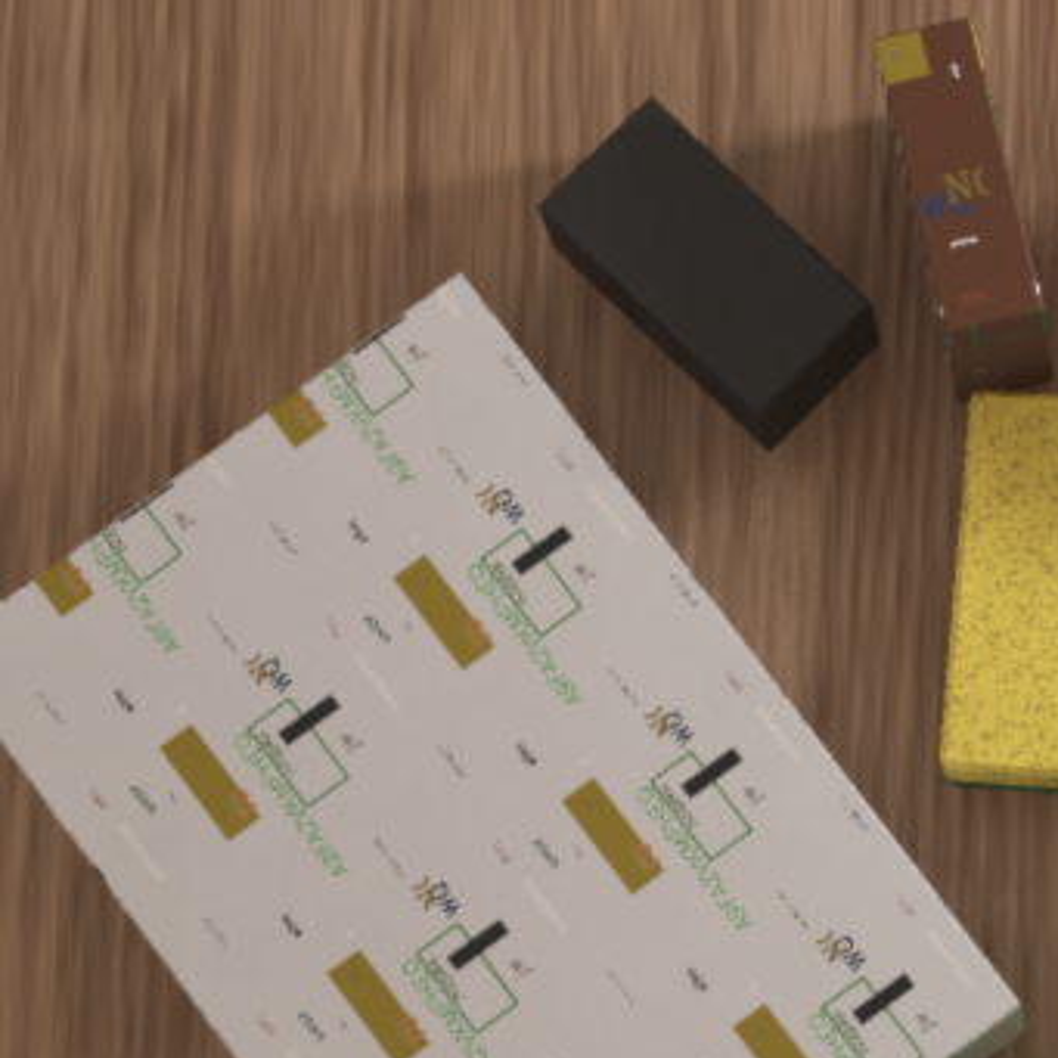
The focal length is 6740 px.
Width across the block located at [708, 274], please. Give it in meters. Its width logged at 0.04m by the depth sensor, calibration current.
0.04m.

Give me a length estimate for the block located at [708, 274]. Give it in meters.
0.08m.

